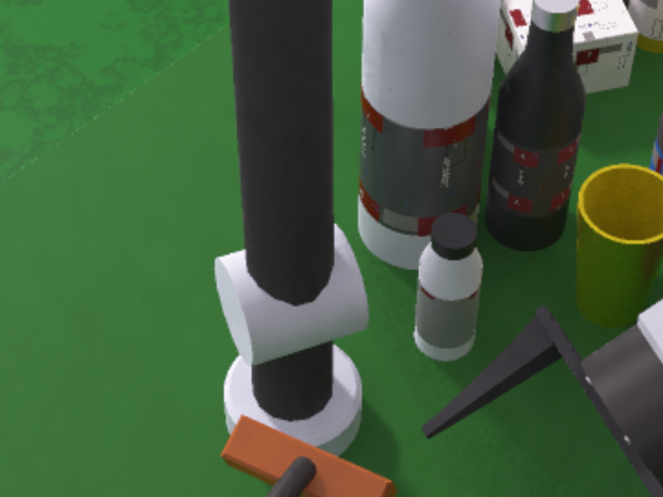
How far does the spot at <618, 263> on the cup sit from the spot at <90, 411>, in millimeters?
371mm
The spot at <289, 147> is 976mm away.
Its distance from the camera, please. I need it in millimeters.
976mm
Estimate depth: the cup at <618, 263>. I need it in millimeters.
1205mm
